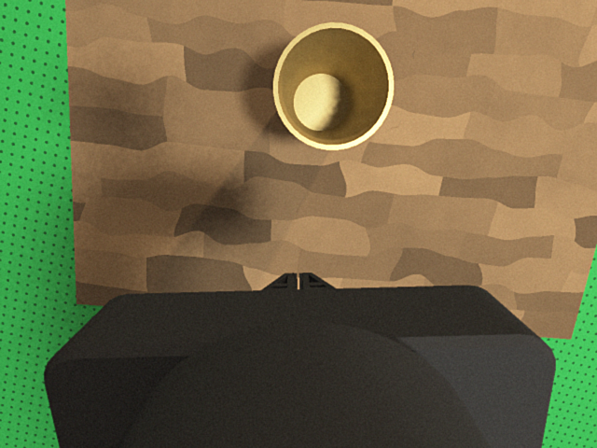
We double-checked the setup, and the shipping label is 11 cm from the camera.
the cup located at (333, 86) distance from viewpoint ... 33.6 cm.
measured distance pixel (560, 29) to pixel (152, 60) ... 36.1 cm.
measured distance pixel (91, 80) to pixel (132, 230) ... 13.8 cm.
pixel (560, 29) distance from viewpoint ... 33.5 cm.
